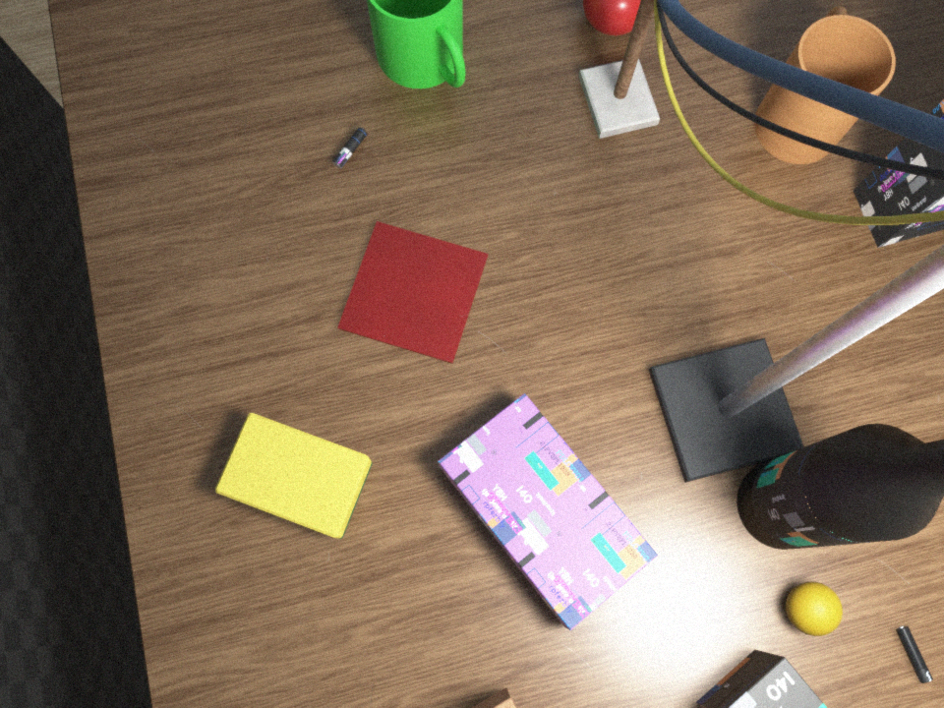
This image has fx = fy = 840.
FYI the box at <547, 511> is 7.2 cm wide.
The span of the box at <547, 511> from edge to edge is 7.2 cm.
